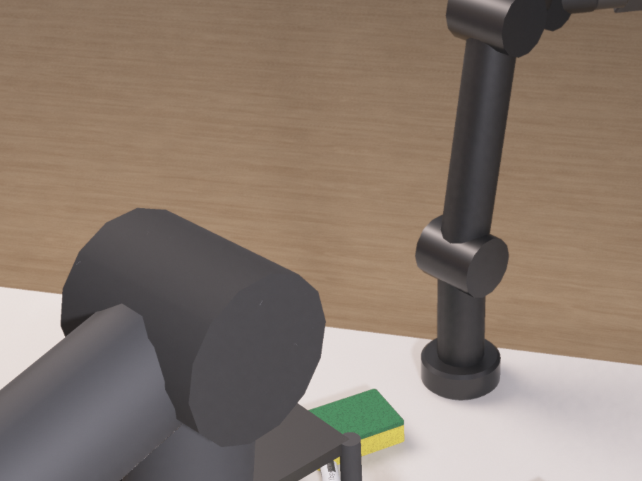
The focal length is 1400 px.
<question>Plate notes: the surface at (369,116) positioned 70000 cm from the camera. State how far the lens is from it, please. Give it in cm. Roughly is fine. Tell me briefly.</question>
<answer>About 413 cm, going by the photo. Is 70000 cm a typo?</answer>
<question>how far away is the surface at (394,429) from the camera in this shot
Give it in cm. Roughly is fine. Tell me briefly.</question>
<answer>It's about 150 cm away.</answer>
